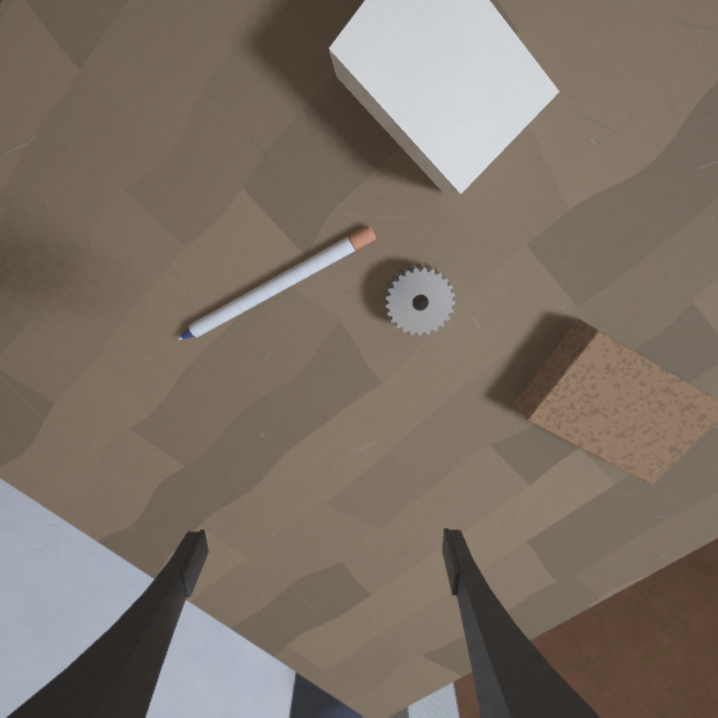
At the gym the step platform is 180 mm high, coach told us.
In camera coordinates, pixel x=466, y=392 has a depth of 301 mm.
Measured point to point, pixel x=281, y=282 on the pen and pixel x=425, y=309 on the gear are 92 mm apart.
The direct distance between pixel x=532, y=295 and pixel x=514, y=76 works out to 129 mm.
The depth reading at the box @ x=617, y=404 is 272 mm.
